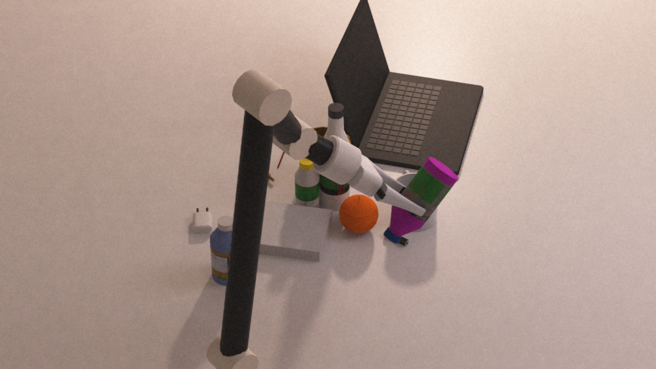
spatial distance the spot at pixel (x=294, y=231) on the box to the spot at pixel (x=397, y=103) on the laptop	0.5 meters
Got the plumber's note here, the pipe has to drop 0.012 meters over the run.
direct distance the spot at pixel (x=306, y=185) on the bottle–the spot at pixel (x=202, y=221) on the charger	0.21 meters
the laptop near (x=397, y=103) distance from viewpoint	2.84 meters
